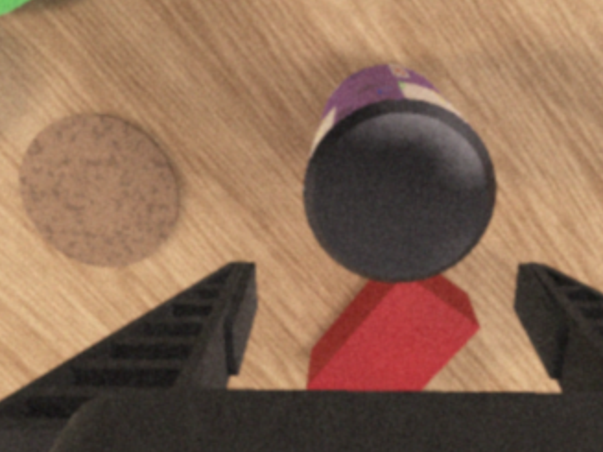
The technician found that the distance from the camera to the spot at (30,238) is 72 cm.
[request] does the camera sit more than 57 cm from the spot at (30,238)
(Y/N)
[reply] Y
